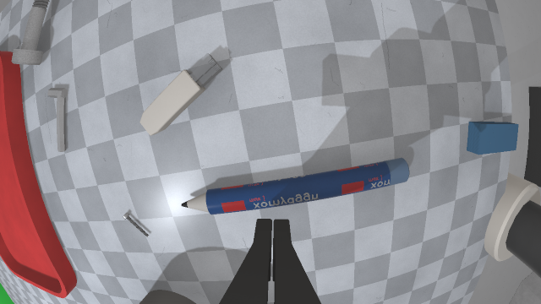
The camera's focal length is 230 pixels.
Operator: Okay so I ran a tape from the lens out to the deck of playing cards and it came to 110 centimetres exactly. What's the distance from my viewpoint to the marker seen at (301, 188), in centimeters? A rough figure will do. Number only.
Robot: 12
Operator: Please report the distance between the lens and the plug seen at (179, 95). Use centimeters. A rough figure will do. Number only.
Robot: 12
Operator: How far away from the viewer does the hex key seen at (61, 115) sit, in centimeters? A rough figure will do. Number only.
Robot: 13
